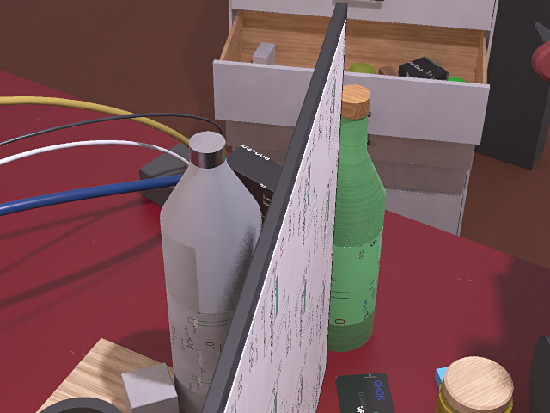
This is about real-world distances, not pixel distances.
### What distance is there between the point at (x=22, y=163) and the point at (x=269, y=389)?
829 mm

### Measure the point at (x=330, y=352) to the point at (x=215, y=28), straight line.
2410 mm

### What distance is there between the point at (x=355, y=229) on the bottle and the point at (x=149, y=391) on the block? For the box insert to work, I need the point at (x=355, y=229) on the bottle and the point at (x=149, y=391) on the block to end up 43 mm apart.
251 mm

